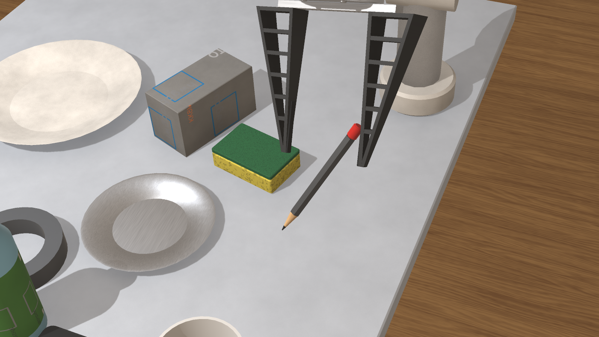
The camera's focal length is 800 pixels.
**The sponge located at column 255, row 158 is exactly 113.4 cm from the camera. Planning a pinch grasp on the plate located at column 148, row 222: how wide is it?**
18.2 cm

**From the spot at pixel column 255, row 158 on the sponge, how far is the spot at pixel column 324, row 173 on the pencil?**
46.4 cm

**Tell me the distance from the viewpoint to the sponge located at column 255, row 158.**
113.4 cm

